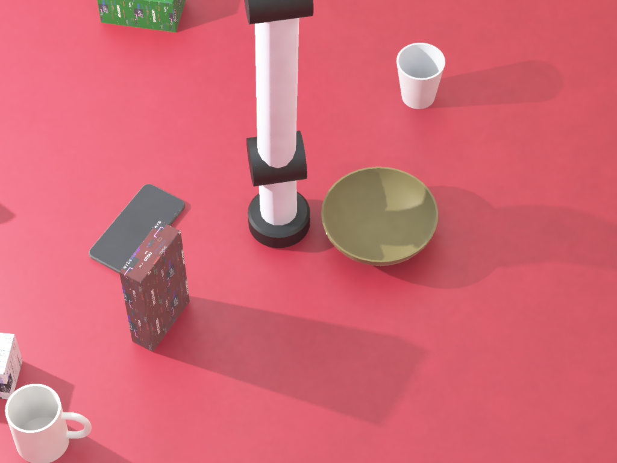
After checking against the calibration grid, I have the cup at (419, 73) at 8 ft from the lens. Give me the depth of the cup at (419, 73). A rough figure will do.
8 ft.
